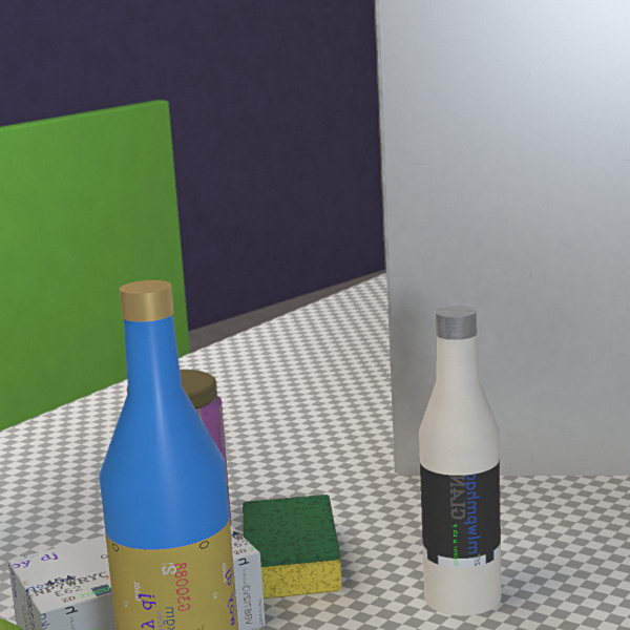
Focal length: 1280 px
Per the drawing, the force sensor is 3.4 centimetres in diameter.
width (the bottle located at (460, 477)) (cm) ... 5.8
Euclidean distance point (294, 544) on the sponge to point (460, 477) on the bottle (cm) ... 16.5
